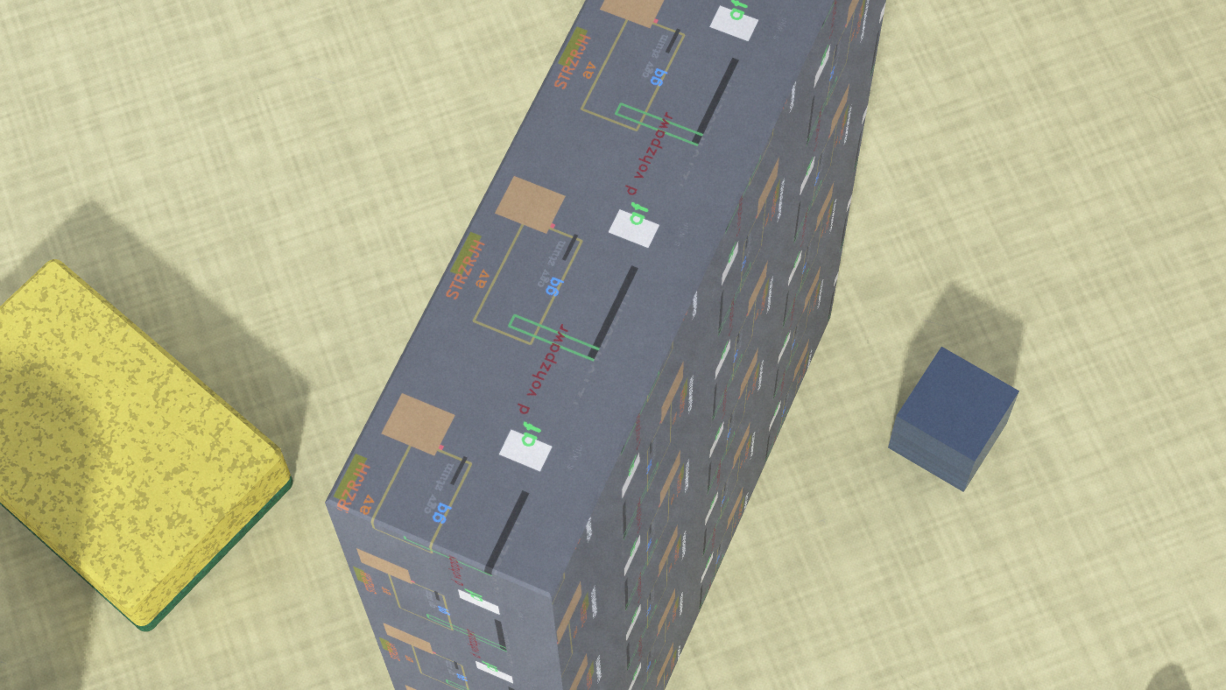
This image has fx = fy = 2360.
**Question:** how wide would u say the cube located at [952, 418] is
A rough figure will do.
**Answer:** 3 cm

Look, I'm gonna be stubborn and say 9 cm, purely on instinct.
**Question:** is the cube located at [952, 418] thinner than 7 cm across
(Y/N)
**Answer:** Y

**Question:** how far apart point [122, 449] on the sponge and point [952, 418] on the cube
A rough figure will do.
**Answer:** 28 cm

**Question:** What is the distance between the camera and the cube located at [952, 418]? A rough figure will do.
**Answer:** 79 cm

